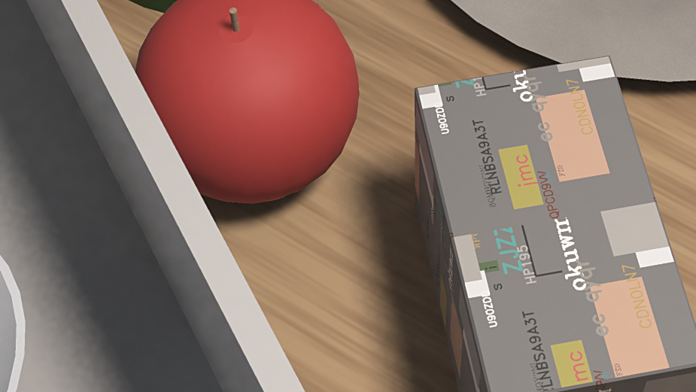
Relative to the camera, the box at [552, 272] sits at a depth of 474 millimeters.
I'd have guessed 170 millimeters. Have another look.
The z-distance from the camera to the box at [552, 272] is 474 millimeters.
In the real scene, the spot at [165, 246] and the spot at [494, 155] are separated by 111 millimeters, point to point.
